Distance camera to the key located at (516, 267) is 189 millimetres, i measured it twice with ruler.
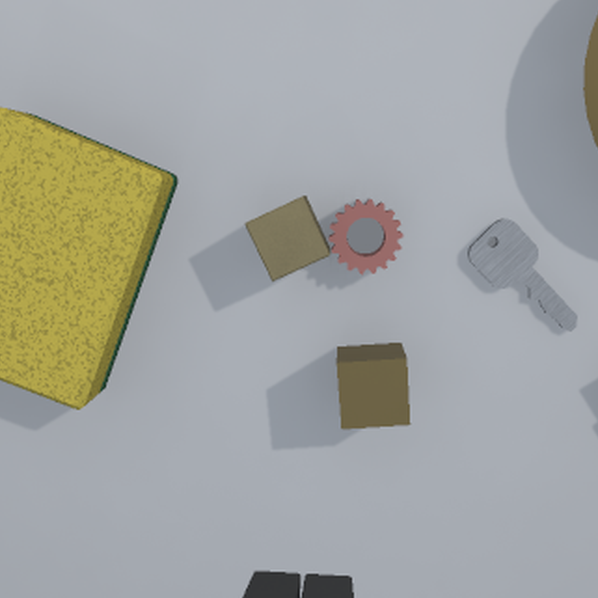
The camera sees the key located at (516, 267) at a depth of 189 millimetres.
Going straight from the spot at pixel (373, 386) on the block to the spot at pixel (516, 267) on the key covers 53 millimetres.
